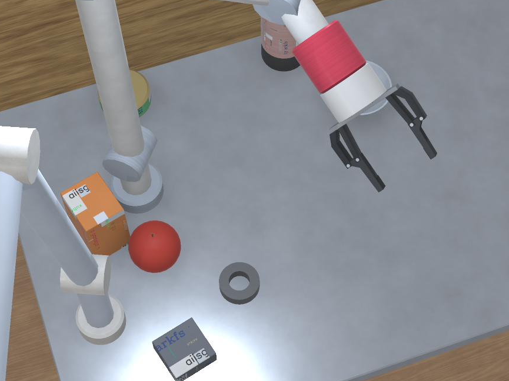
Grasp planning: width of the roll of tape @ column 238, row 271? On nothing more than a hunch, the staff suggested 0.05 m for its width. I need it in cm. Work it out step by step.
Distance ≈ 190.2 cm
Opposite edges: (219, 283), (259, 283)
Span in the image = 259 − 219 = 40 px
Focal length ≈ 1250 px
True span = distance × span in the image ÷ focal length = 190.2 × 40 ÷ 1250 = 6.1 cm
